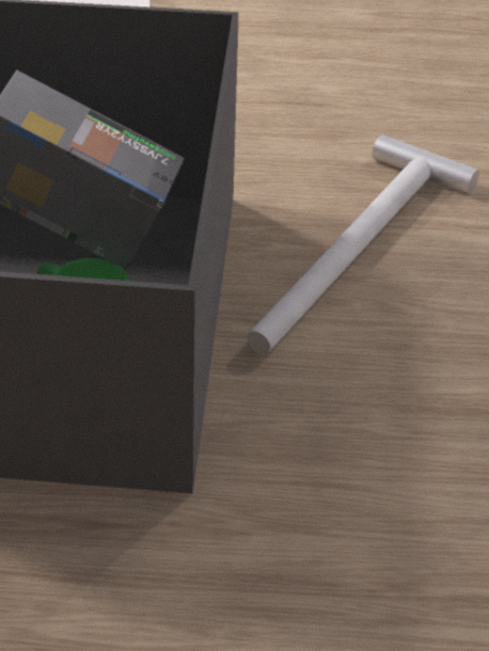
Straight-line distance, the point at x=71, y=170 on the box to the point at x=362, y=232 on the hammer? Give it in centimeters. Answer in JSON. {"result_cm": 33.1}
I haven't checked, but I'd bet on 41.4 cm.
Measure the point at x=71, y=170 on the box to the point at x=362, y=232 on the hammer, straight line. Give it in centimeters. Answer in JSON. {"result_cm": 33.1}
